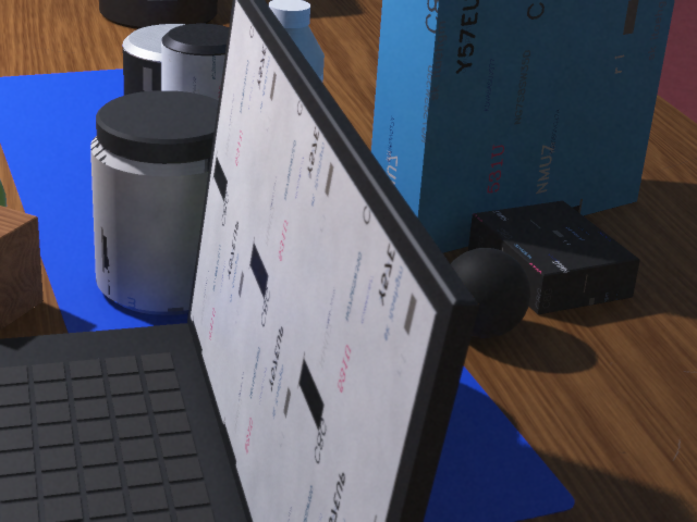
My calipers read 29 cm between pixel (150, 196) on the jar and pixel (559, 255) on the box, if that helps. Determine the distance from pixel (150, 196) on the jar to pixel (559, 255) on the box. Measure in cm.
29
